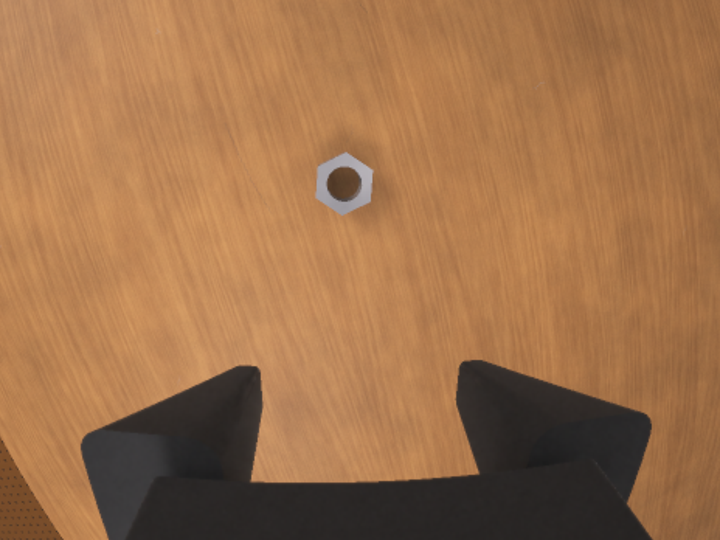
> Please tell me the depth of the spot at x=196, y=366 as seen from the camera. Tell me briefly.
Around 26 cm.
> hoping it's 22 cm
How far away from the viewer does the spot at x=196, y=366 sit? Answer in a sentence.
The depth is 26 cm.
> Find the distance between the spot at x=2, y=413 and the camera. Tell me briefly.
About 26 cm from the camera.
